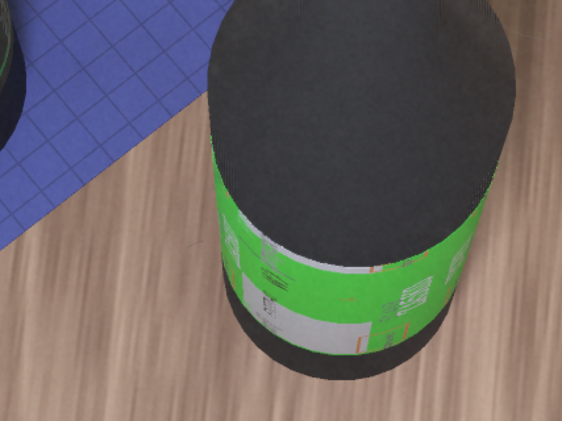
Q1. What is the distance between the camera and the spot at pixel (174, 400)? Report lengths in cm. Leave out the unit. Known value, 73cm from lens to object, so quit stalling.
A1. 73

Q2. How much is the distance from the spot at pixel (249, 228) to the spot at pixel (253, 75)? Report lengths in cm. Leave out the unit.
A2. 7

